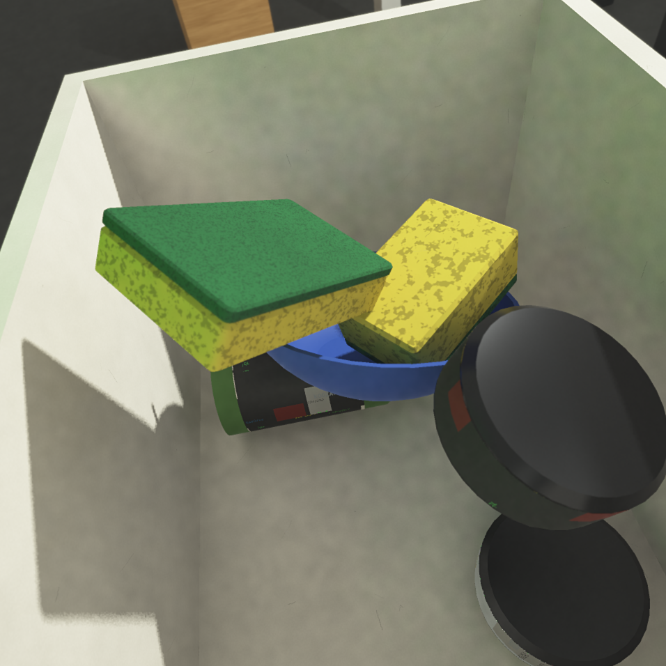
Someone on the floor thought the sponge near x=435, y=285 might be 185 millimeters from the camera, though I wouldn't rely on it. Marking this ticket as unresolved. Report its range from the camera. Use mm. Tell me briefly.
The depth is 253 mm.
